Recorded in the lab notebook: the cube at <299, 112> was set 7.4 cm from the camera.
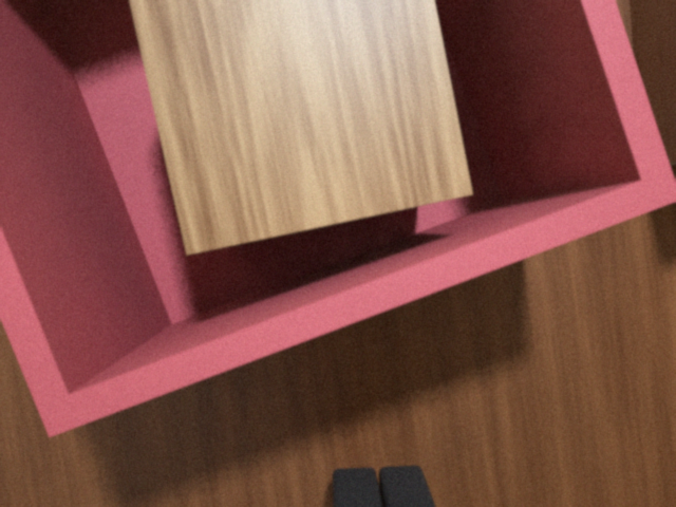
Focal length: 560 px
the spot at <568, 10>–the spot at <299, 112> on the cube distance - 3.6 cm.
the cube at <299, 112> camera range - 7.4 cm.
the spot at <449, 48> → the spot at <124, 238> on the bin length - 7.4 cm.
